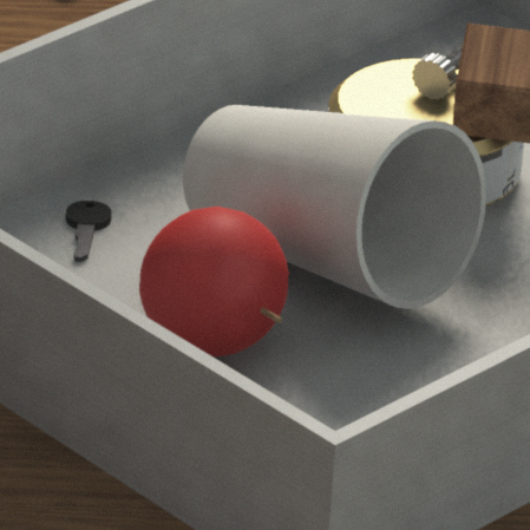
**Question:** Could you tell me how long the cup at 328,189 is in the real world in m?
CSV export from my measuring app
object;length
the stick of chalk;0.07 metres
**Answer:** approx. 0.13 metres

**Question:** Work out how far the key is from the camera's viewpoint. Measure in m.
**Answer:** approx. 1.72 metres

